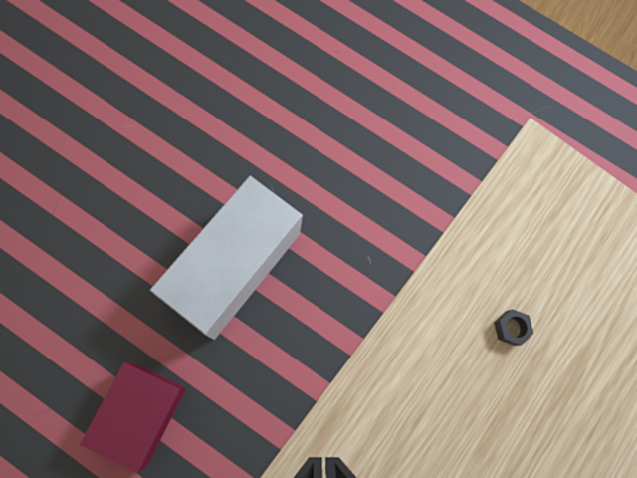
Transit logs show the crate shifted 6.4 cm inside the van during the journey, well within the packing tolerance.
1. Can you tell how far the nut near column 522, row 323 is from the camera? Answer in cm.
~26.3 cm.
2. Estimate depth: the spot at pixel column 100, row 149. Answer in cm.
~27.6 cm.
